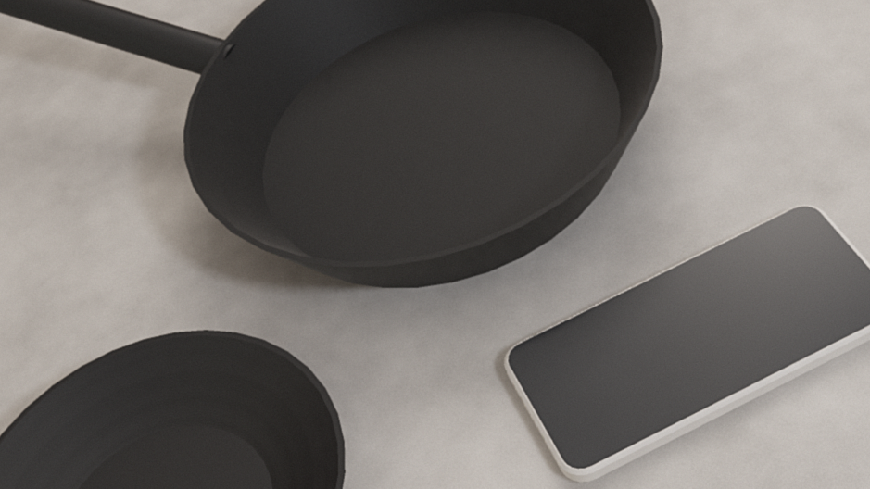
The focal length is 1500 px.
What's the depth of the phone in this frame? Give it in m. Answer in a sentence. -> The camera is separated from the phone by 0.624 m.
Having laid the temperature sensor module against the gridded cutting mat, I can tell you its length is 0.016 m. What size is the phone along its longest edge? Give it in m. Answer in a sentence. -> Along its longest axis, the phone measures 0.156 m.
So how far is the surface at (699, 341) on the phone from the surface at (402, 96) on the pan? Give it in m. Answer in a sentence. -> The vector from the surface at (699, 341) on the phone to the surface at (402, 96) on the pan has a length of 0.232 m.
